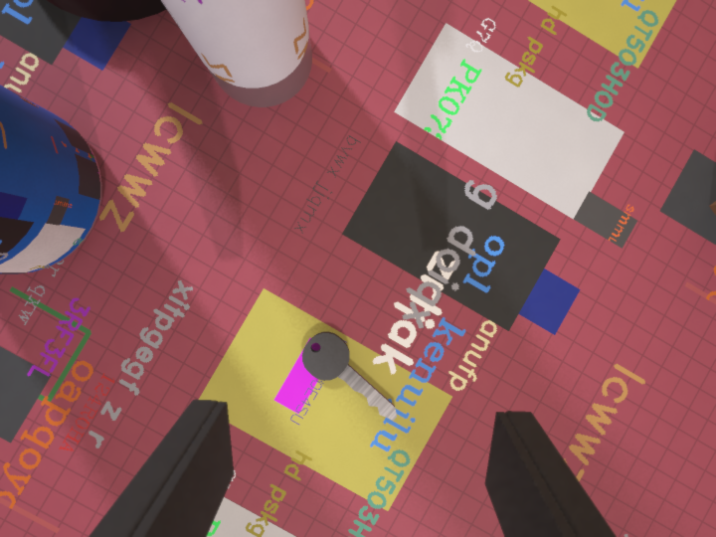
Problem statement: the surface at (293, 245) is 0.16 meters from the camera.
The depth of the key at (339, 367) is 0.16 meters.
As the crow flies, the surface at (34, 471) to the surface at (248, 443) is 0.1 meters.
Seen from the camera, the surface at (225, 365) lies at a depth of 0.16 meters.
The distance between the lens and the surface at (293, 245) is 0.16 meters.
